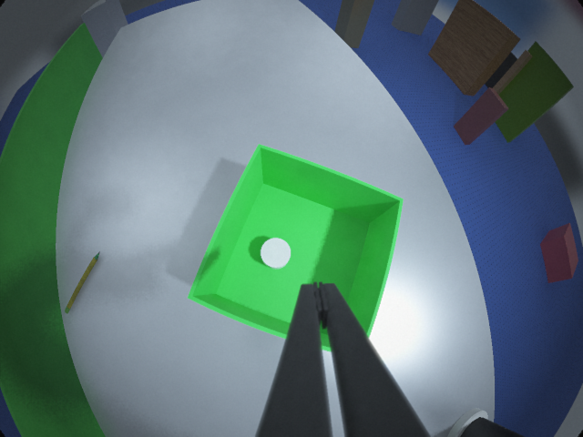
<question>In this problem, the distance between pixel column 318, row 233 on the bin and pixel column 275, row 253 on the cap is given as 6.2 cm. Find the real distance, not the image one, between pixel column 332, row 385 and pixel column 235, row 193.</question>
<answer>It comes to 24.1 cm.</answer>
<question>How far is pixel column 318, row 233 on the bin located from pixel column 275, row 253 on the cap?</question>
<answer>6.2 cm</answer>
